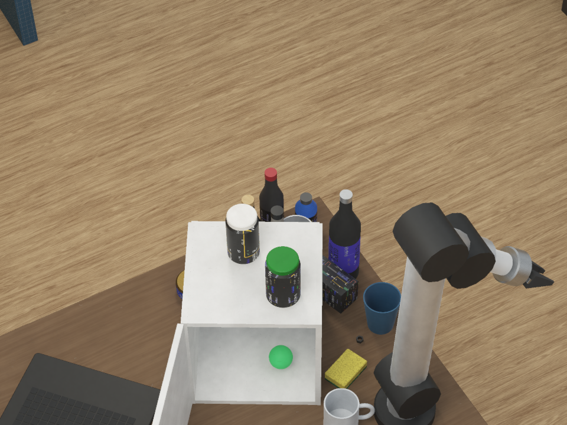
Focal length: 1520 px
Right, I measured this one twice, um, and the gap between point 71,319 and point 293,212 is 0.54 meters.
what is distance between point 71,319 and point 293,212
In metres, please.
0.54 meters.
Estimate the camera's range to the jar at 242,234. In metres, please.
2.81 meters.
